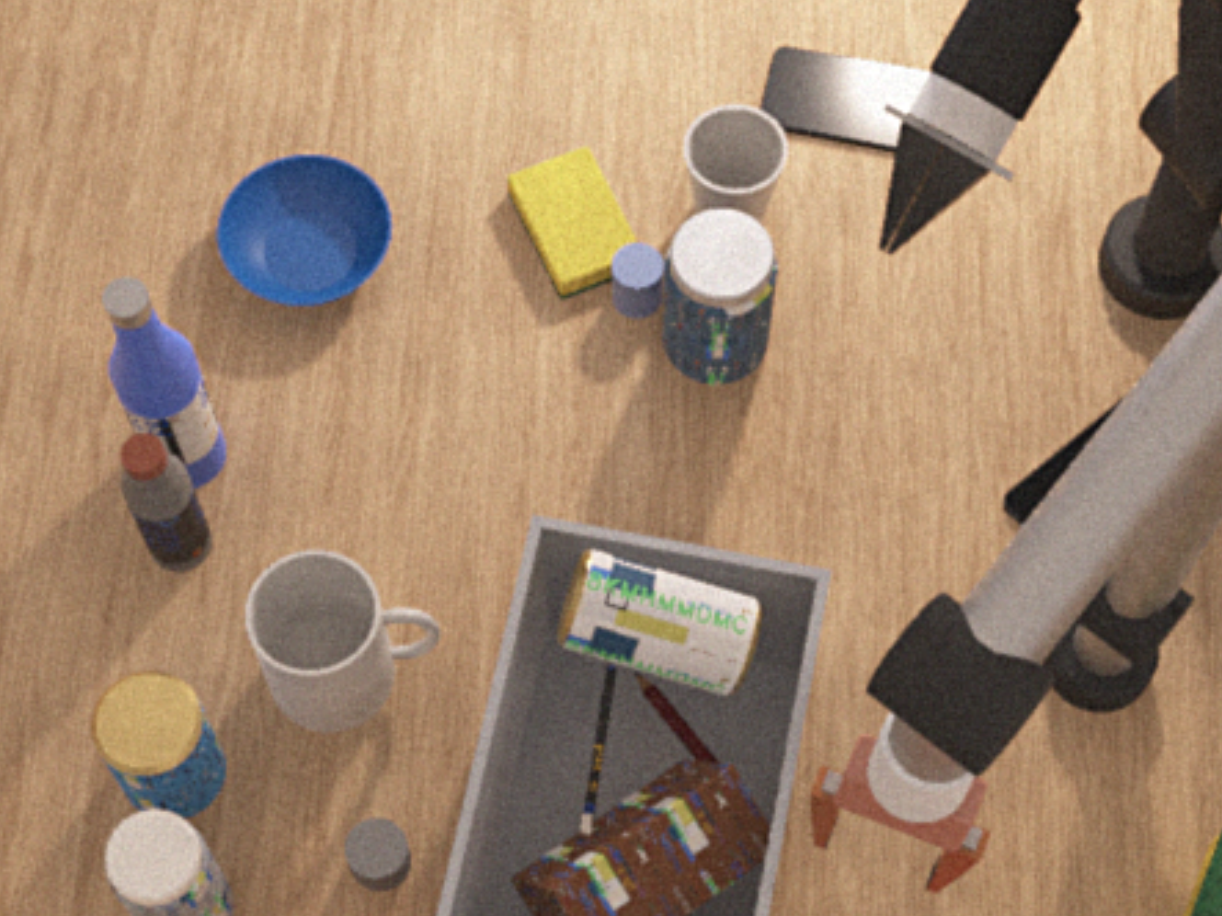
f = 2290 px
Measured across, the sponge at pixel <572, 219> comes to 0.07 m.
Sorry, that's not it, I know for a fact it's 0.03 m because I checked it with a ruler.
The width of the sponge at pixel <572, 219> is 0.03 m.
